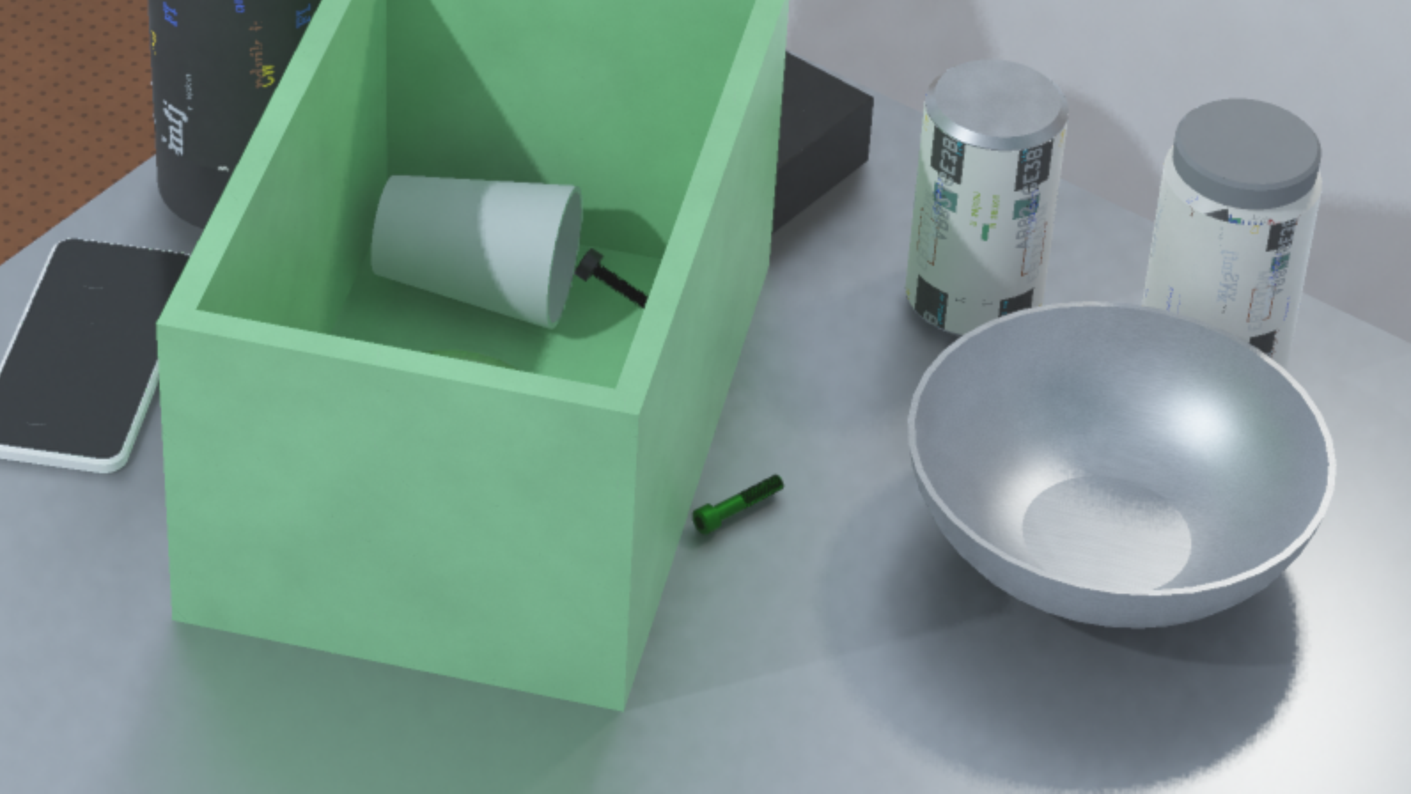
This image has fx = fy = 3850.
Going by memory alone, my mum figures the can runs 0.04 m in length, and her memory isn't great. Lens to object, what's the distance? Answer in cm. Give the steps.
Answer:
Real size ≈ 12.8 cm
Edges: (973, 328), (1001, 60)
Size in pixels = √((1001 - 973)² + (328 - 60)²) = 269 px
Depth = focal length × real size / size in pixels = 3850 × 12.8 / 269 = 183.2 cm
